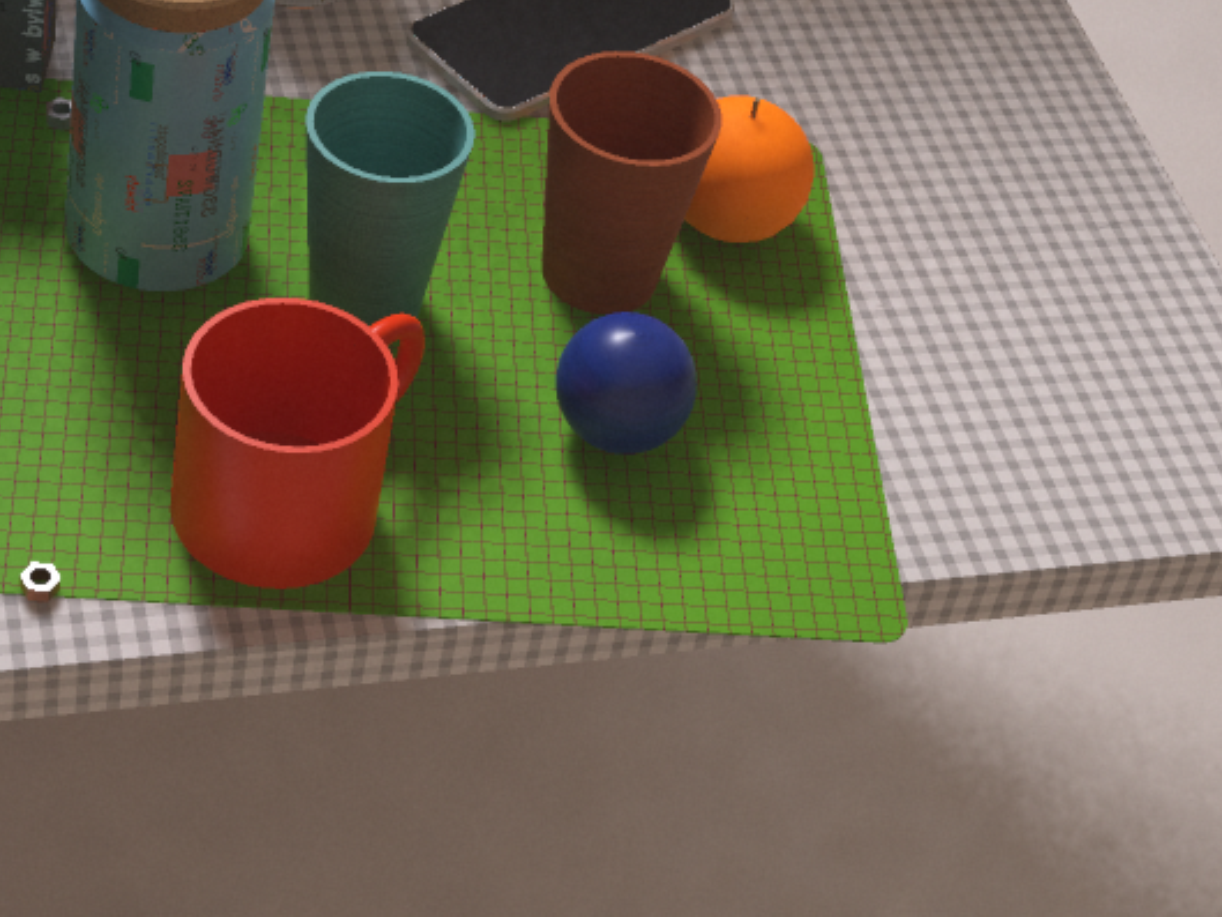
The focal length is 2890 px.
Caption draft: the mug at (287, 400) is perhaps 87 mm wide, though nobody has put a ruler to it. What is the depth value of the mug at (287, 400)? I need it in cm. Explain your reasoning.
Actual size ≈ 7.7 cm
Opposite edges: (177, 427), (385, 459)
Size in the image = √((385 − 177)² + (459 − 427)²) = 210 px
Depth = focal length × actual size / size in the image = 2890 × 7.7 / 210 = 106.0 cm
